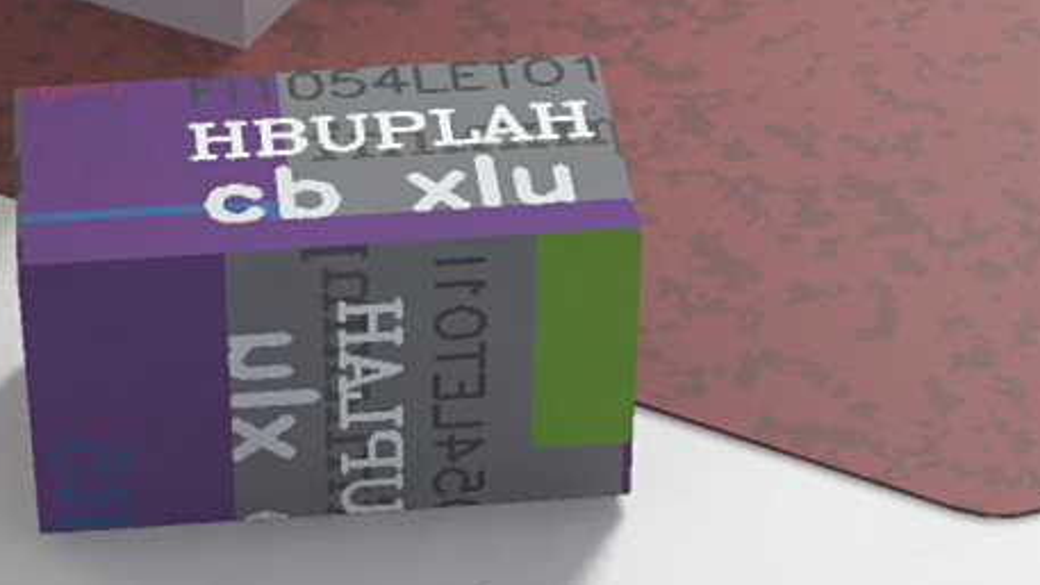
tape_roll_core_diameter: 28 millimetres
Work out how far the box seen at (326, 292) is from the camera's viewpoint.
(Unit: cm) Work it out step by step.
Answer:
True span ≈ 7.9 cm
Endpoints: (21, 311), (641, 270)
Span in pixels = √((641 − 21)² + (311 − 270)²) = 621 px
Focal length ≈ 3470 px
Depth = focal length × true span ÷ span in pixels = 3470 × 7.9 ÷ 621 = 44.1 cm
